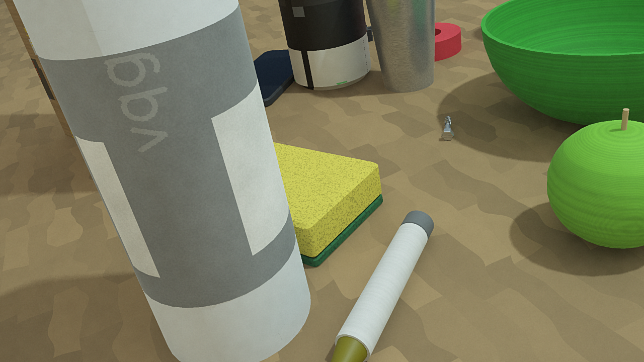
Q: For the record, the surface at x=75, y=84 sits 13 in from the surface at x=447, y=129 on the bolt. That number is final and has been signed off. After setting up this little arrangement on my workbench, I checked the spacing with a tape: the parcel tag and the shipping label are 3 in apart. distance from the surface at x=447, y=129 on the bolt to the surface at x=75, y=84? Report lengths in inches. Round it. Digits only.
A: 13
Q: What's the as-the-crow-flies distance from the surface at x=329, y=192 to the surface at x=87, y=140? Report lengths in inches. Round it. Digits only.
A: 7
